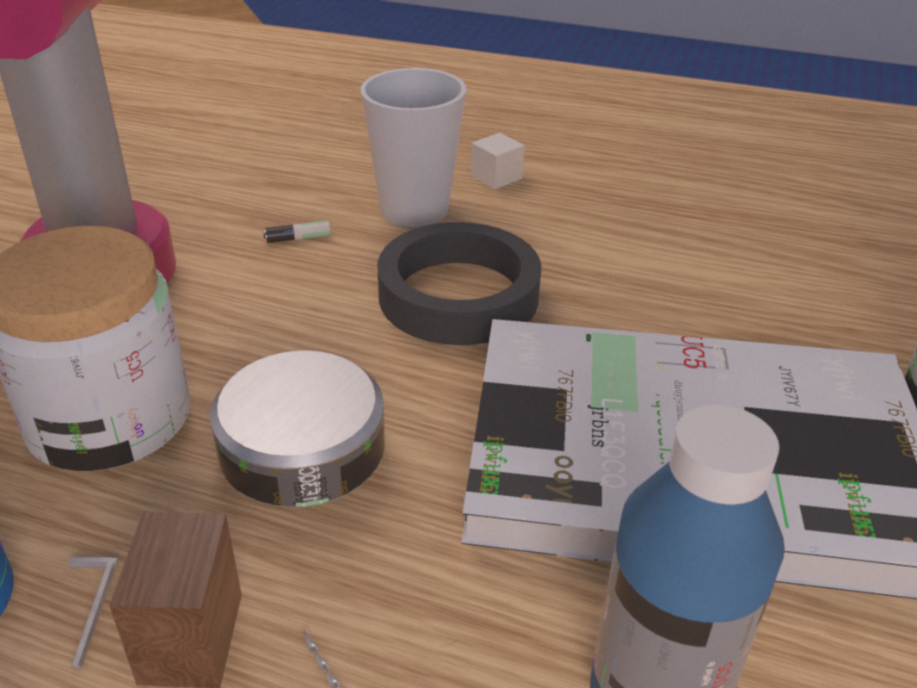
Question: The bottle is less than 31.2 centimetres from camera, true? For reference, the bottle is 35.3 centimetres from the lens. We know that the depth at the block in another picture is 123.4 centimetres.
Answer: No

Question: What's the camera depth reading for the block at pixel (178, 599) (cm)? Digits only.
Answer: 42.1

